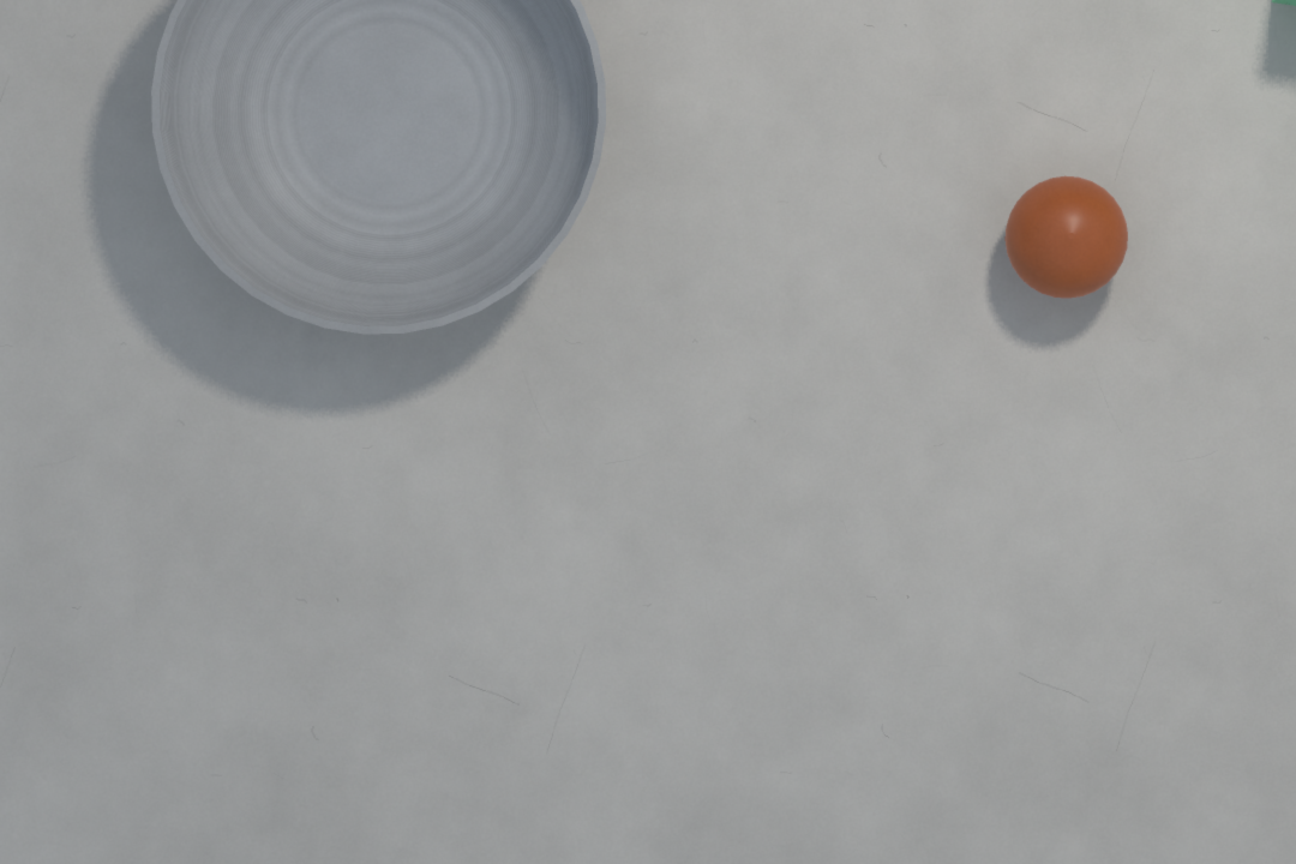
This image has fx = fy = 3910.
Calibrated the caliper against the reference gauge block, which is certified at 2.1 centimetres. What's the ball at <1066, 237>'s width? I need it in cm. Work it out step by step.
Depth ≈ 147.6 cm
Edge pixels: (1006, 237), (1127, 237)
Span in pixels = 1127 - 1006 = 121 px
Physical span = depth * span in pixels / focal length = 147.6 * 121 / 3910 = 4.6 cm
